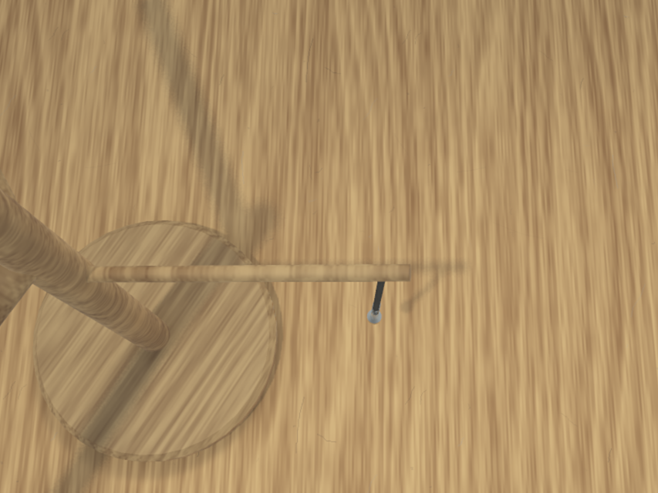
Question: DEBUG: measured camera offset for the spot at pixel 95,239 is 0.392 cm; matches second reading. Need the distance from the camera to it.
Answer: Roughly 0.392 metres. The 0.392 cm figure must have the wrong number or unit.

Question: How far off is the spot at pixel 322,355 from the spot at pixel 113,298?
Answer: 0.13 metres

